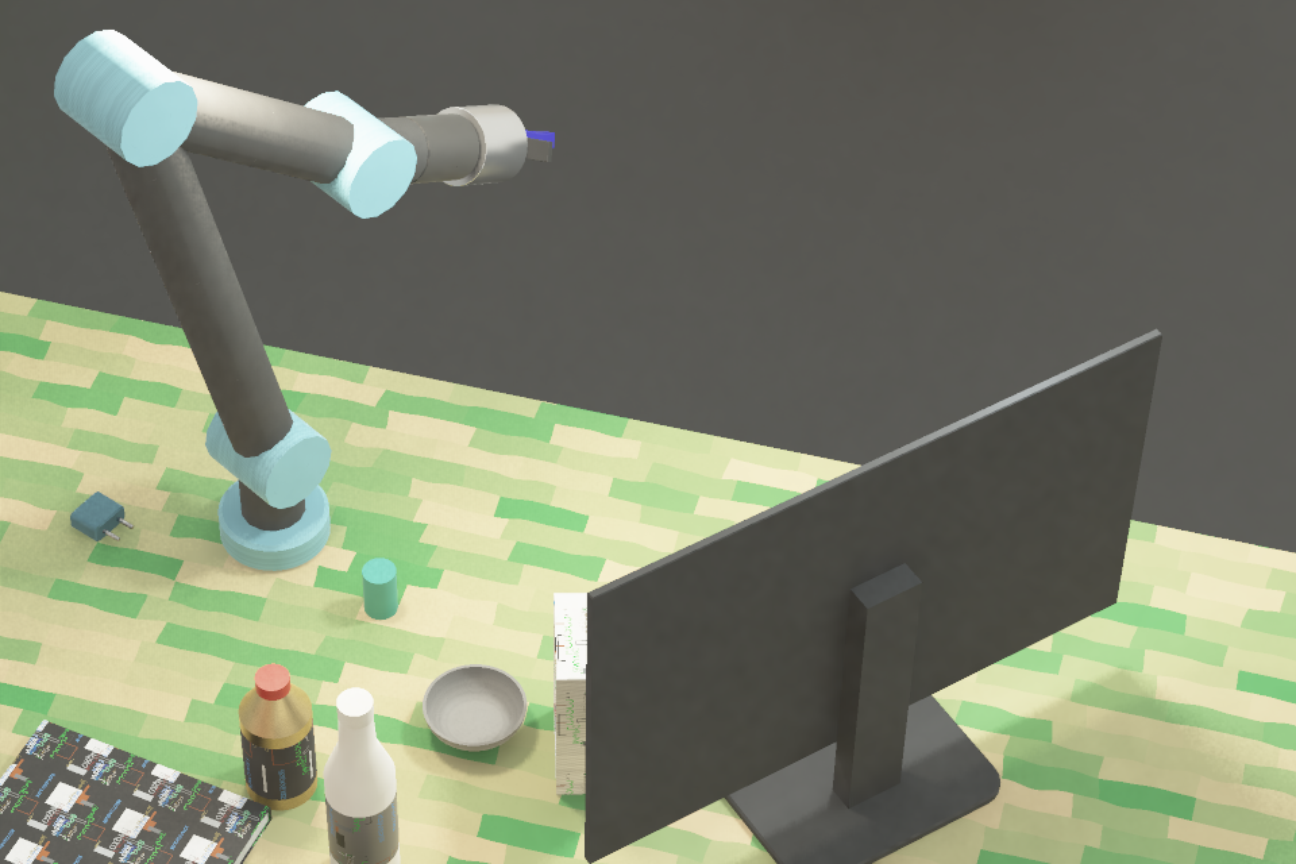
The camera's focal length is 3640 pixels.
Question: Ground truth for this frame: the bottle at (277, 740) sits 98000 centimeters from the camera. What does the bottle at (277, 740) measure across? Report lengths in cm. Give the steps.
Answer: 98000 centimeters can't be right, so I'll go by the picture.
Depth ~ 312.8 cm
Endpoints: (242, 740), (313, 733)
Span in the image = sqrt((313 - 242)**2 + (740 - 733)**2) = 71 px
Physical span = depth * span in the image / focal length = 312.8 * 71 / 3640 = 6.1 cm
